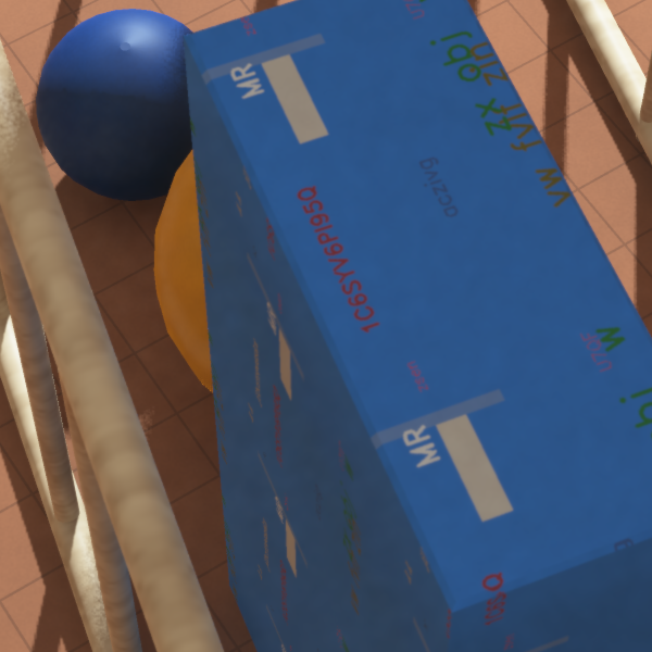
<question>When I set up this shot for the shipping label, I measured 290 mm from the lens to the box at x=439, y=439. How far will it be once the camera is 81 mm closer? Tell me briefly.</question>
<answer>That comes to 209 mm.</answer>
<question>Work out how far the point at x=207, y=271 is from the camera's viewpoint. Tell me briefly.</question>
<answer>The depth is 369 mm.</answer>
